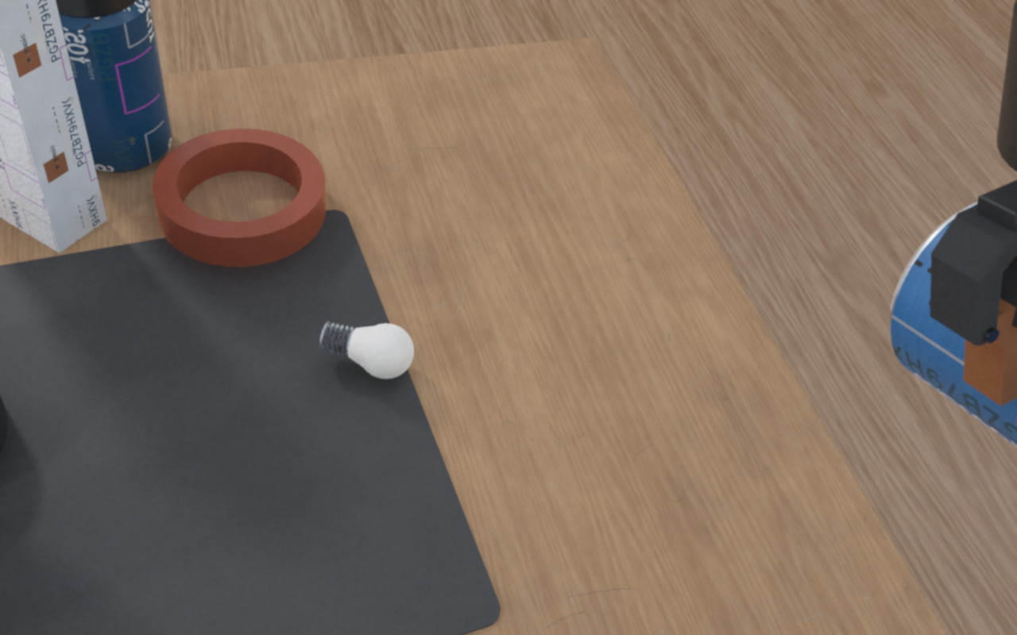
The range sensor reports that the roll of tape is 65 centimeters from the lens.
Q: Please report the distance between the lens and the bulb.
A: Depth: 59.8 centimeters.
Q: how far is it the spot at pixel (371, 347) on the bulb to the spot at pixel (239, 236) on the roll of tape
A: It comes to 11.9 centimeters.
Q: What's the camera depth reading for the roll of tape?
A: The camera is 65 centimeters from the roll of tape.
